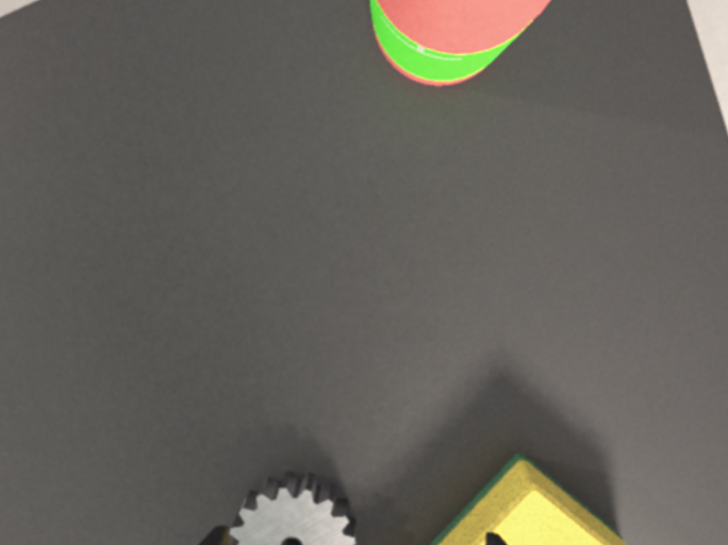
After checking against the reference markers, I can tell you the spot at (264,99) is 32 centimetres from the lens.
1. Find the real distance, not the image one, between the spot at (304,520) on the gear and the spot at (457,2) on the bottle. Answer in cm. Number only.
24.5
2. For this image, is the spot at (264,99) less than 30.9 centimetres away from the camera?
No
